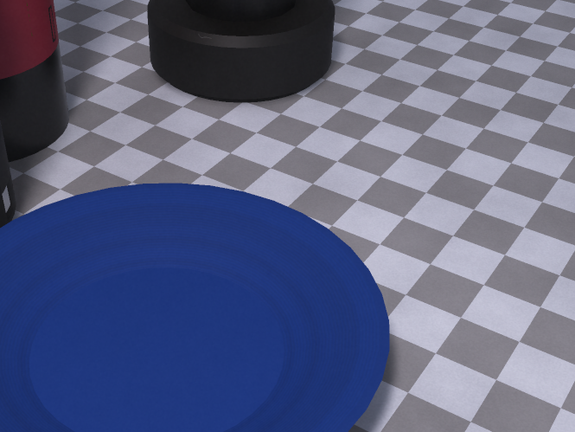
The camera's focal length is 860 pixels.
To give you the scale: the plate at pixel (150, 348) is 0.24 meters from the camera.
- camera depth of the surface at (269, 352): 0.24 meters
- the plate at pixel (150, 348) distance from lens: 0.24 meters
